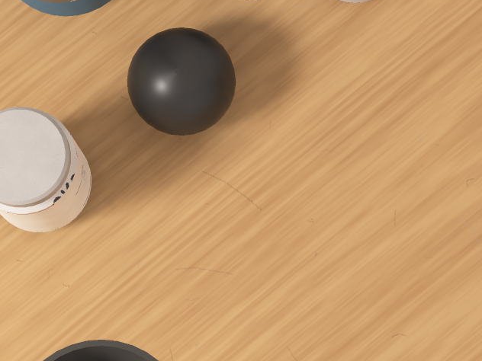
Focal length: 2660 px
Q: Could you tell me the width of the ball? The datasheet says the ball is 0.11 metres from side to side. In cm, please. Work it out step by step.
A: Physical size = 11.0 cm (from the question)
There's nothing to calculate: the width is 11.0 cm.
